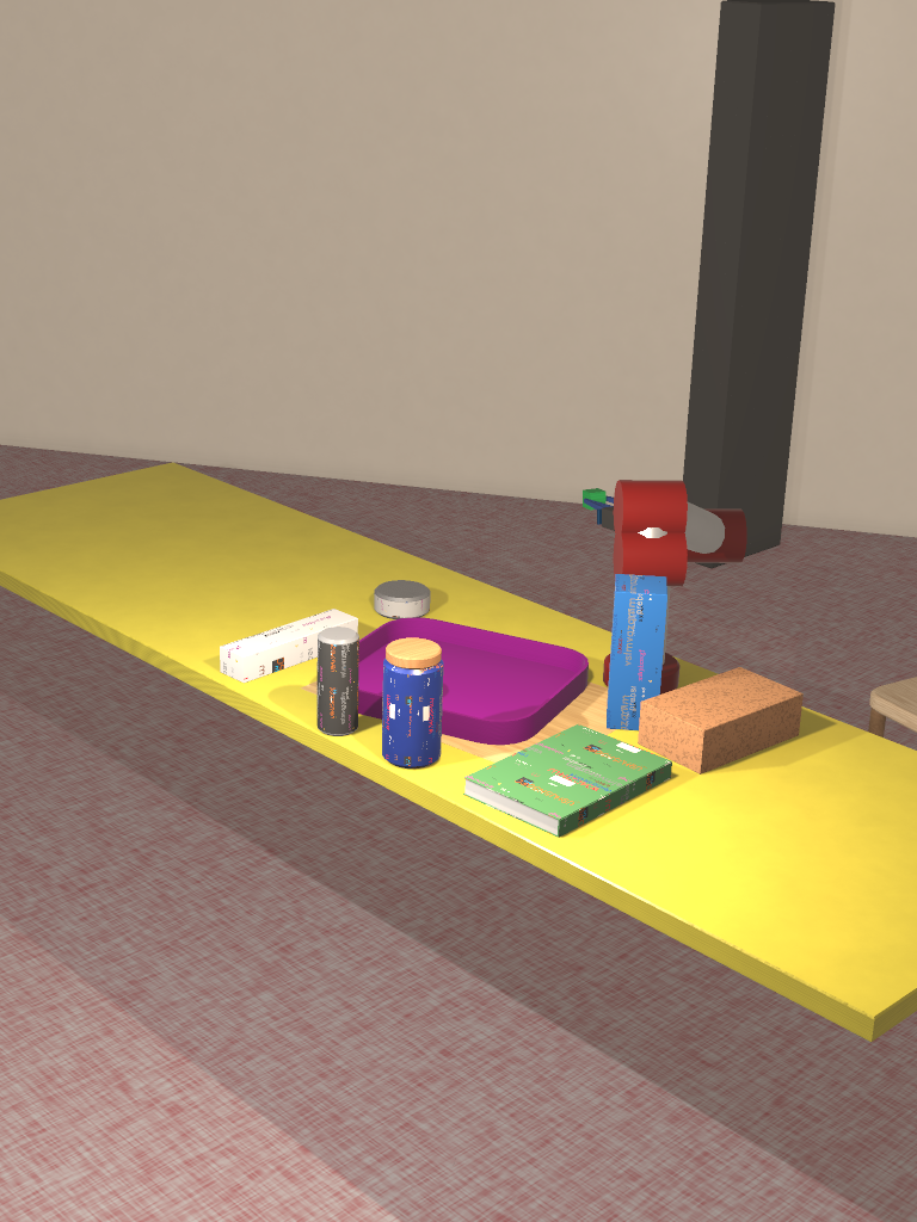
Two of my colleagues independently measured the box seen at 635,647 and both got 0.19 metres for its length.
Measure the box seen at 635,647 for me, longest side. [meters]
0.19 metres

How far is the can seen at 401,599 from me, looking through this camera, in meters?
2.47 metres

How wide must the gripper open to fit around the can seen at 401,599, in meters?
0.08 metres

